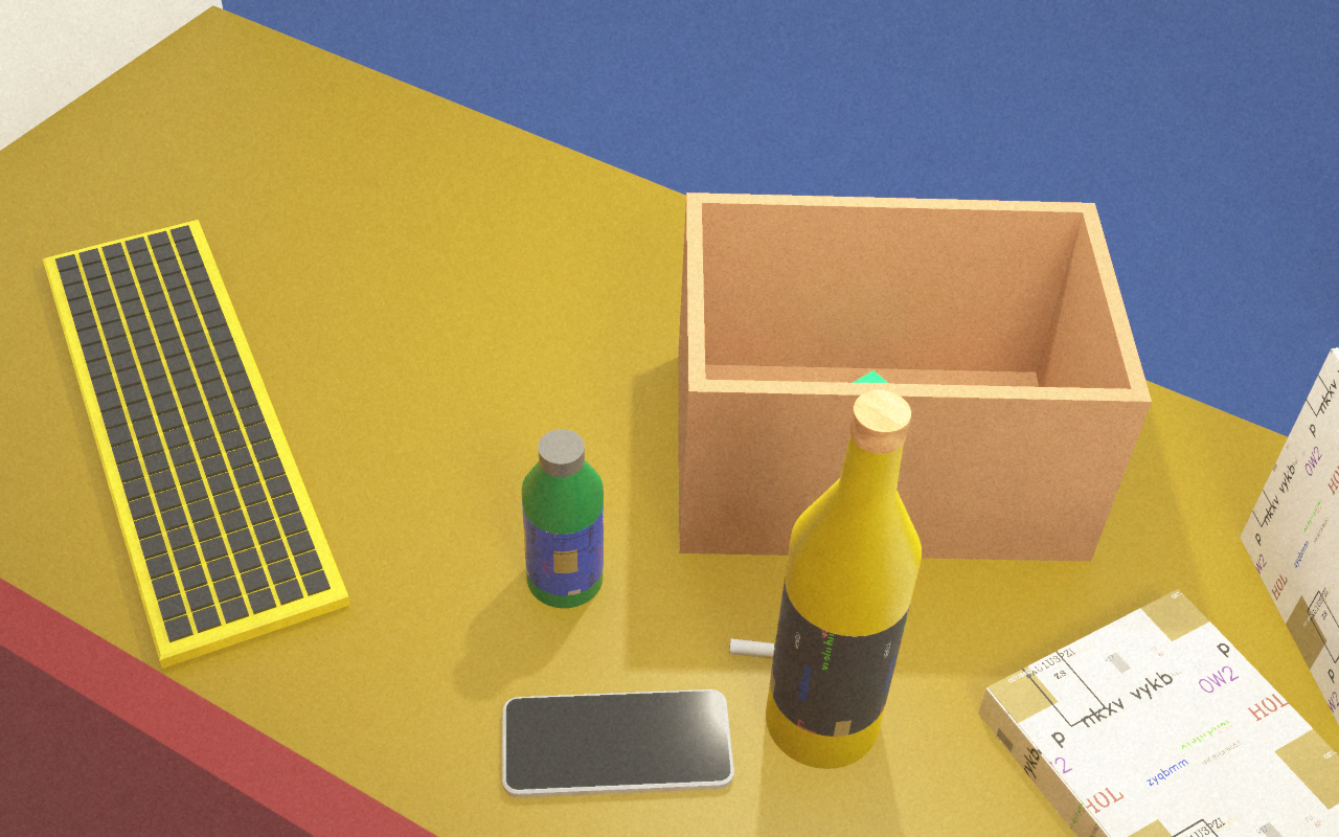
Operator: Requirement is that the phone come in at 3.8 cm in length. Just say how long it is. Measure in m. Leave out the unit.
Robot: 0.147
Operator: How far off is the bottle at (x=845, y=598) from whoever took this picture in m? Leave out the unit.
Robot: 0.878
